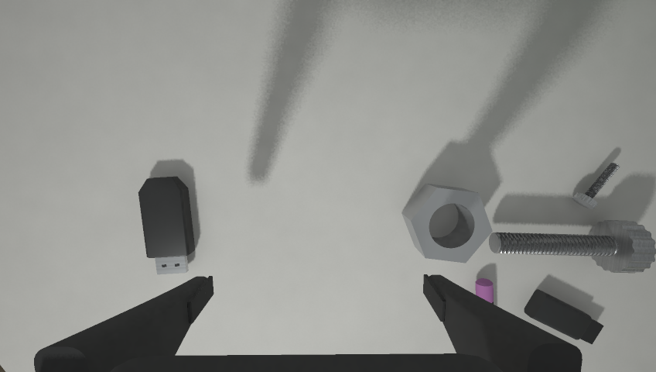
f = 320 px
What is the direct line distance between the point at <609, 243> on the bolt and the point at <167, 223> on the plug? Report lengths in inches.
About 7.9 inches.
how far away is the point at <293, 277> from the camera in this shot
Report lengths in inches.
About 6.3 inches.
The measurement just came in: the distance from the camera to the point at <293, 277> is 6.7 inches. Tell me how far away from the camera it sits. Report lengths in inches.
6.7 inches.
